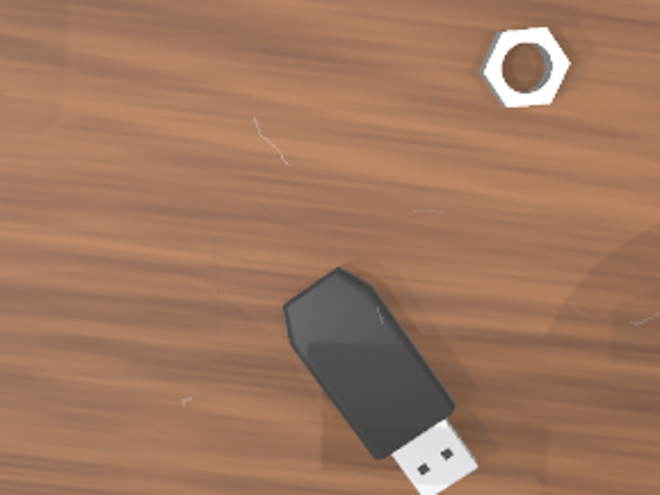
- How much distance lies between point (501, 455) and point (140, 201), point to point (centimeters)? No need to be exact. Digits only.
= 8
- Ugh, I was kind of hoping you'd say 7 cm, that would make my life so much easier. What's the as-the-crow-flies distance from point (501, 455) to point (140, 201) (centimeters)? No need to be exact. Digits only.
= 8
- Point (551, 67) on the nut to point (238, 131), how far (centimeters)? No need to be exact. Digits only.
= 6
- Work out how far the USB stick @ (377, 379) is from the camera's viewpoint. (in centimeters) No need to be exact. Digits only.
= 20
